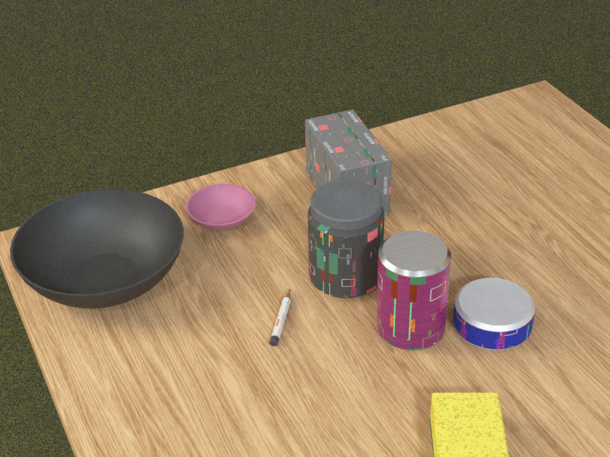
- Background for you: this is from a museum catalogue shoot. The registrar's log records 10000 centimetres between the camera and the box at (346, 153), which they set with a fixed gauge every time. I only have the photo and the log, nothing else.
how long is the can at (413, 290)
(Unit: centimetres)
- 12.6 centimetres
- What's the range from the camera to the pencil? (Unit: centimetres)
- 116.1 centimetres
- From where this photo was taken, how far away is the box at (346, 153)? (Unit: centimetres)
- It looks closer to 128.6 centimetres, so I'd double-check that 10000 centimetres.
